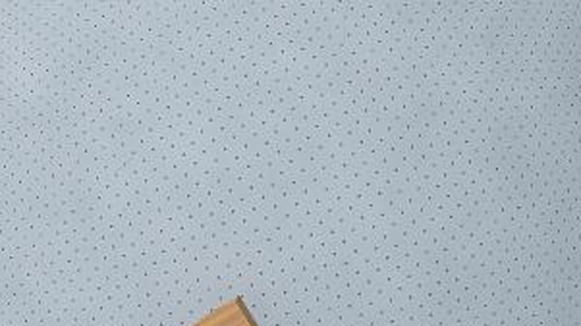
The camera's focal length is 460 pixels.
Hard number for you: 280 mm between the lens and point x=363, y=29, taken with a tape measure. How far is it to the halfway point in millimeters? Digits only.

140

